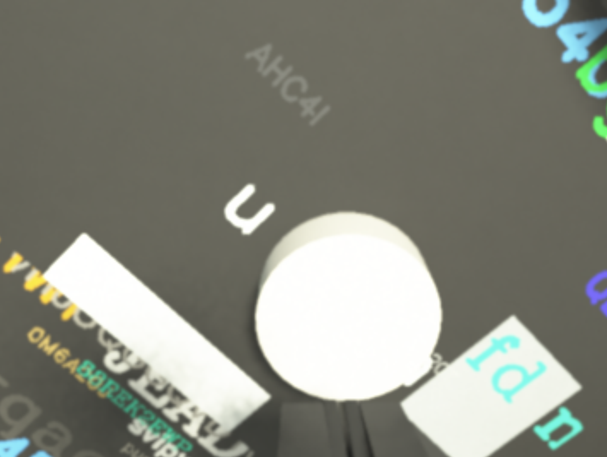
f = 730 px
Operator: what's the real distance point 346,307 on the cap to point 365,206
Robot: around 23 mm
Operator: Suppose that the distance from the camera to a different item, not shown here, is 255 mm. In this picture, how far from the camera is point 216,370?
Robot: around 174 mm
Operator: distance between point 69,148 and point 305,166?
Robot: around 51 mm
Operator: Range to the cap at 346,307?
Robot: around 152 mm
